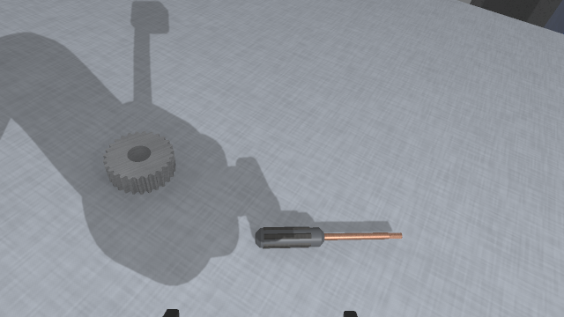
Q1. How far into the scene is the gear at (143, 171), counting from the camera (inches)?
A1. 9.8 inches

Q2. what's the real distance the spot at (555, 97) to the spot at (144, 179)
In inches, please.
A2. 18.4 inches

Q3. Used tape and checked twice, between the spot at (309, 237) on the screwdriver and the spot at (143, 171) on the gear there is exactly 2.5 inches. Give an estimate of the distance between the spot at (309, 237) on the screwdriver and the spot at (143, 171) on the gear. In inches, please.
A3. 2.5 inches

